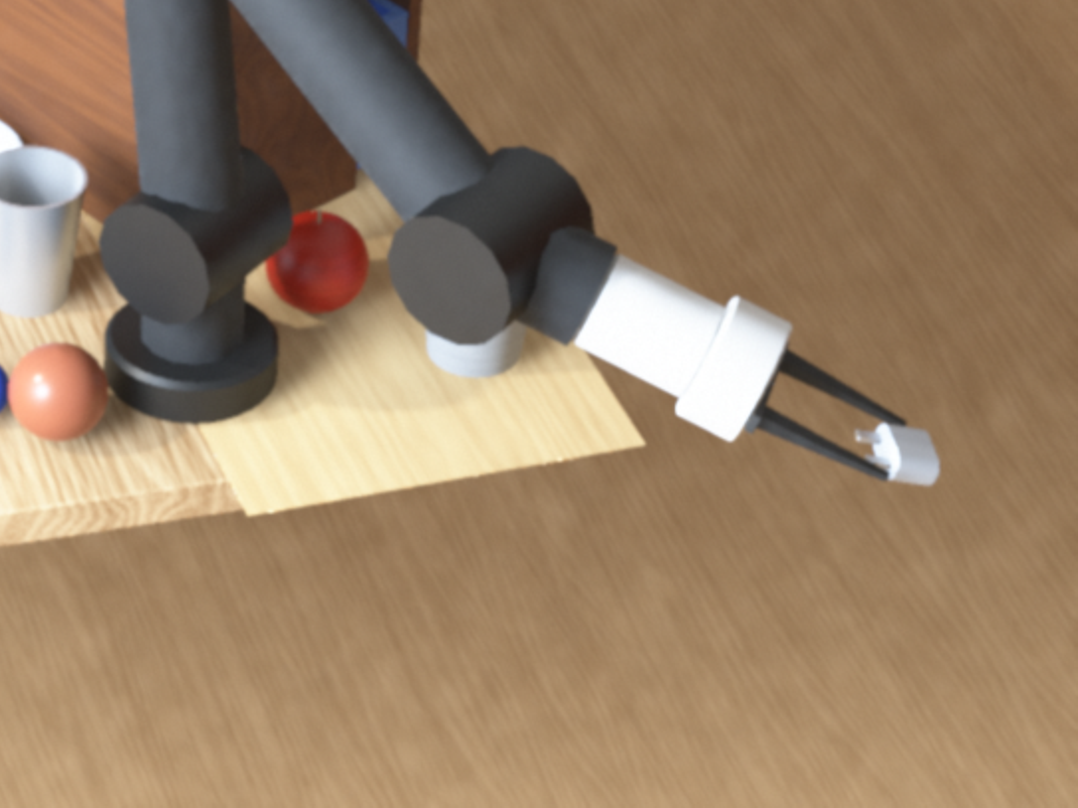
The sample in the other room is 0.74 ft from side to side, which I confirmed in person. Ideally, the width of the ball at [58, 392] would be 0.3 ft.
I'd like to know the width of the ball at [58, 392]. 0.2 ft.
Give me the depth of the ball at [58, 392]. 12.4 ft.
